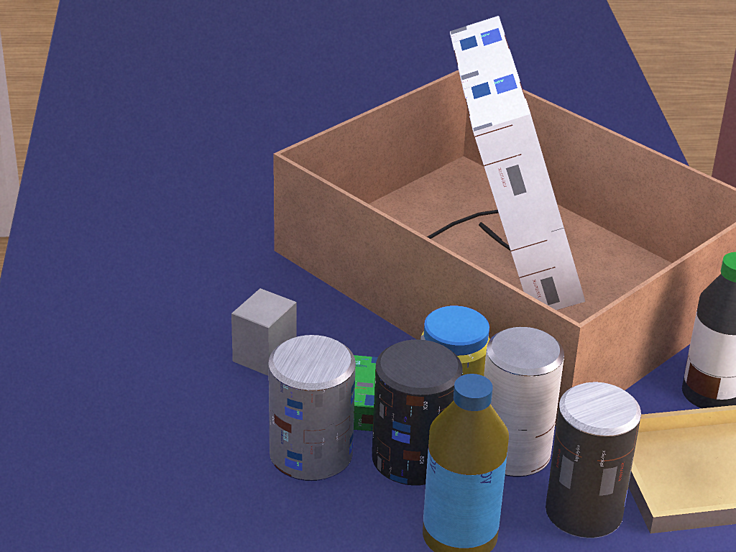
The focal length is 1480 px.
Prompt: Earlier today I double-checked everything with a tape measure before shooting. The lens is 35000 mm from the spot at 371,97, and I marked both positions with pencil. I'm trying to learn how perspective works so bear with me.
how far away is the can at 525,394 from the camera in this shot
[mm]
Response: It's about 1246 mm away.

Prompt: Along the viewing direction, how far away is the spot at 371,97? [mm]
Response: About 1873 mm, going by the photo. Is 35000 mm a typo?

